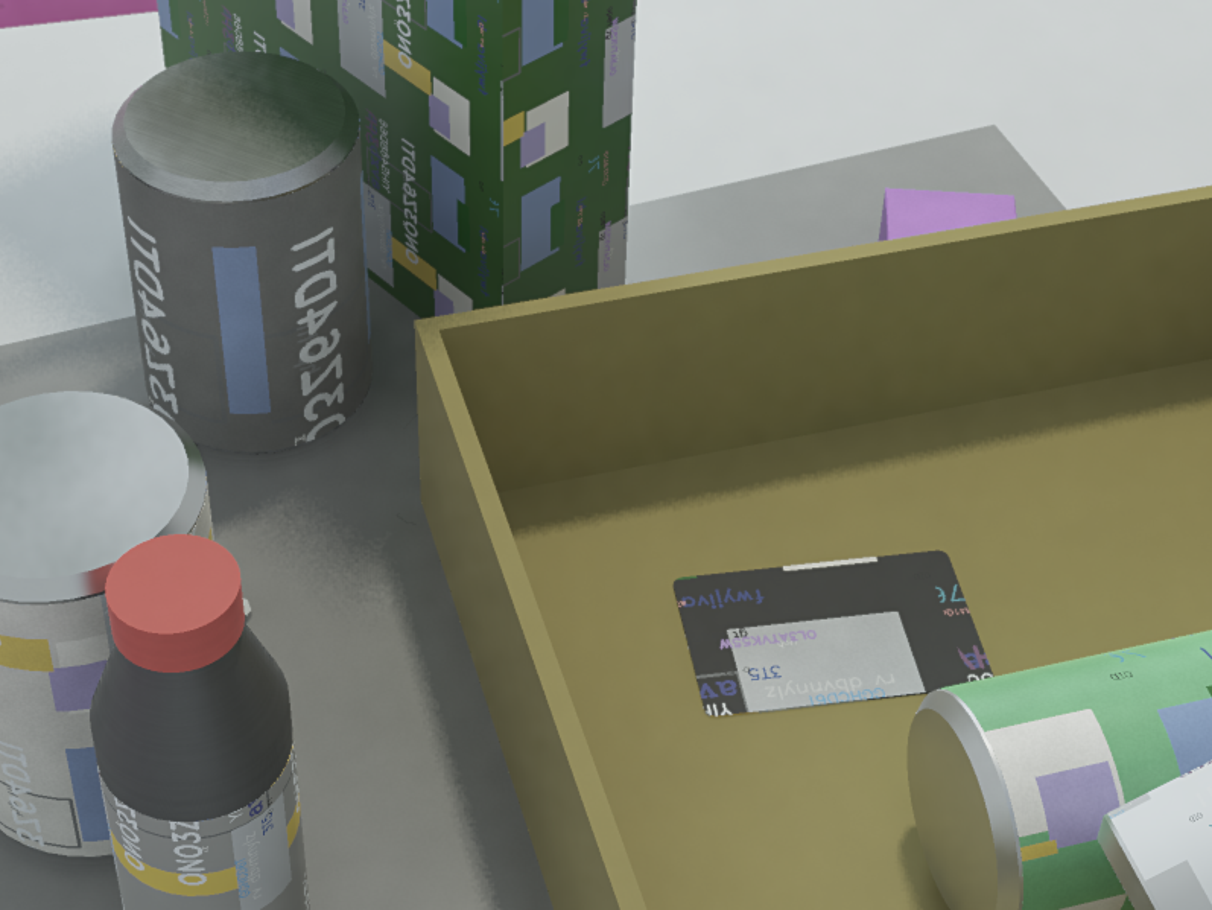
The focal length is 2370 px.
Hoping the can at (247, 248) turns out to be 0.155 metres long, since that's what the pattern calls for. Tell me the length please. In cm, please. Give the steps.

Depth ≈ 74.1 cm
Opposite edges: (232, 52), (252, 453)
Size in the image = √((252 - 232)² + (453 - 52)²) = 401 px
Actual size = depth · size in the image / focal length = 74.1 · 401 / 2370 = 12.5 cm
